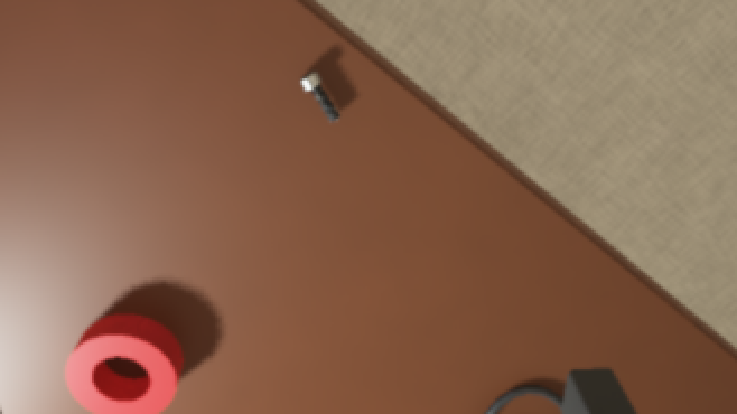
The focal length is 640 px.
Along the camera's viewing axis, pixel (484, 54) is 96 cm out.
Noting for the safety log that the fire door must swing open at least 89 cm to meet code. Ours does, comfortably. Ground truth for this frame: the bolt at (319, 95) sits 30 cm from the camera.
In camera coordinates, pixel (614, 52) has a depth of 98 cm.
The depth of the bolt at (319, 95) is 30 cm.
